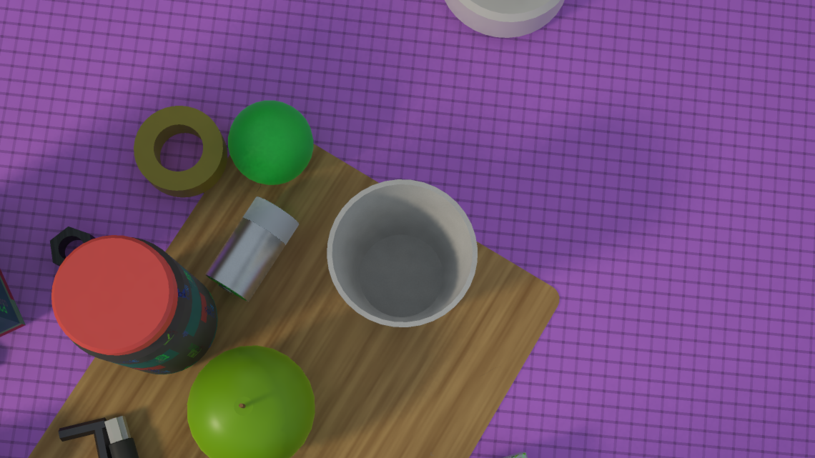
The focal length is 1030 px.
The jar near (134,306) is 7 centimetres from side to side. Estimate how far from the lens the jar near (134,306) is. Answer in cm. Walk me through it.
True size = 7.0 cm (given)
Edge pixels: (118, 364), (153, 244)
Size in the image = √((153 − 118)² + (364 − 244)²) = 125 px
Depth = focal length × true size / size in the image = 1030 × 7.0 / 125 = 57.7 cm
